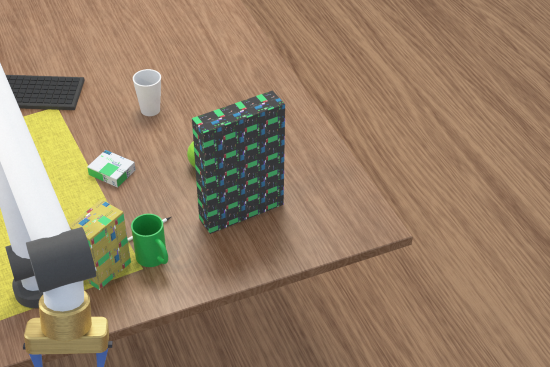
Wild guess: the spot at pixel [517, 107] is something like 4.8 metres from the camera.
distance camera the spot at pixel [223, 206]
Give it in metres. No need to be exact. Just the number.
2.1
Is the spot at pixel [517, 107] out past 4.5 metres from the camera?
No.
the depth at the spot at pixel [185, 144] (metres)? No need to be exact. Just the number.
2.3
